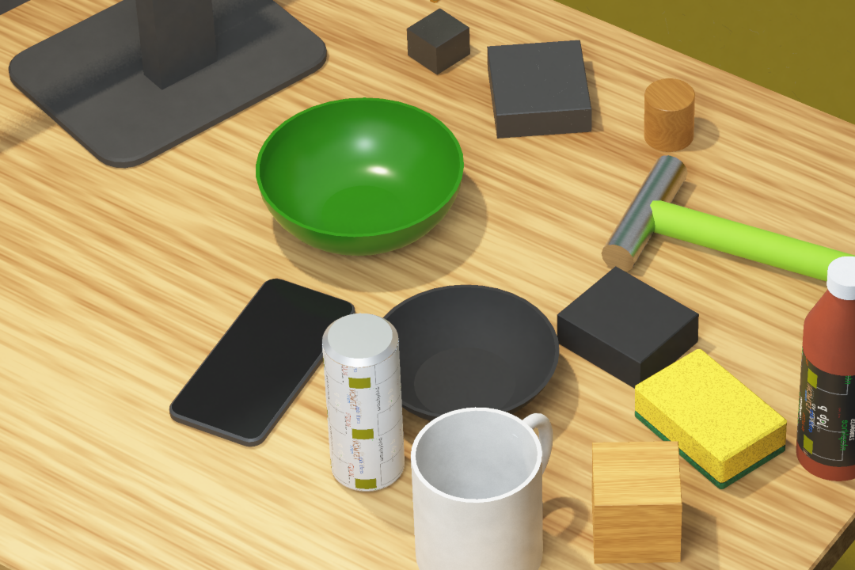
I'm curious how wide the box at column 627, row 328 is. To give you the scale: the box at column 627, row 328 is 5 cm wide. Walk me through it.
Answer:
True span ~ 5.0 cm (from the question)
Answer: 5.0 cm
